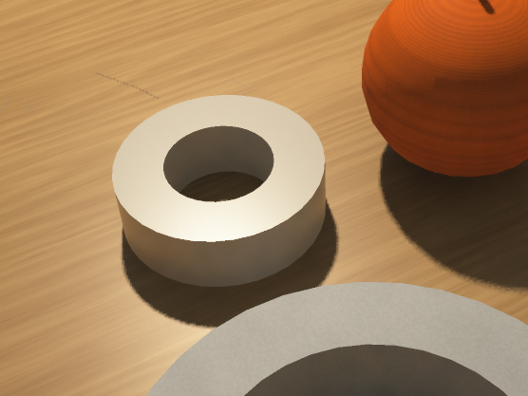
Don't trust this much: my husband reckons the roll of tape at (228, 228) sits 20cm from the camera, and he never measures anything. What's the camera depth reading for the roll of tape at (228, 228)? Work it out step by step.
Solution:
Physical span: about 5.9 cm
Opposite edges: (115, 190), (325, 190)
Span in pixels = 325 - 115 = 210 px
Focal length: about 950 px
Distance from the camera = focal length * physical span / span in pixels = 950 * 5.9 / 210 = 26.7 cm
